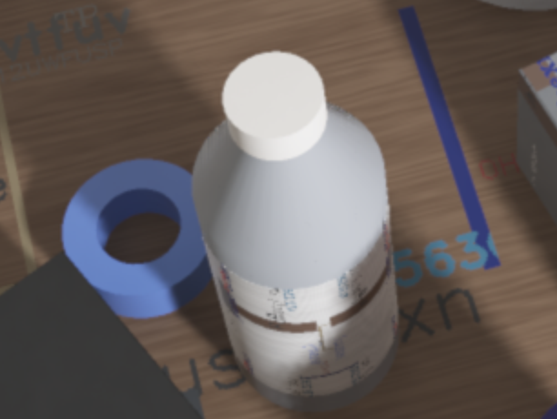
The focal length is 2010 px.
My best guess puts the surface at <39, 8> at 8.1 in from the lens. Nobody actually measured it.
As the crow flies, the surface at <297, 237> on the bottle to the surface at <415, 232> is 5.8 in.
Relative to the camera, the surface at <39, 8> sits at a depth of 32.4 in.
